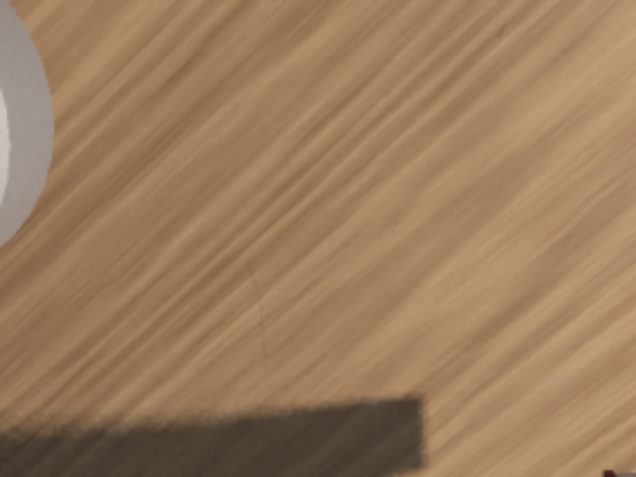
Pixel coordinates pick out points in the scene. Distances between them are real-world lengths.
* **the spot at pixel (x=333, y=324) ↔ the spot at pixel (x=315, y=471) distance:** 25 mm
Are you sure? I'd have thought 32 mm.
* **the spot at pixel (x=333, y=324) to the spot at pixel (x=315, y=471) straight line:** 25 mm
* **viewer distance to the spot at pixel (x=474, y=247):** 120 mm
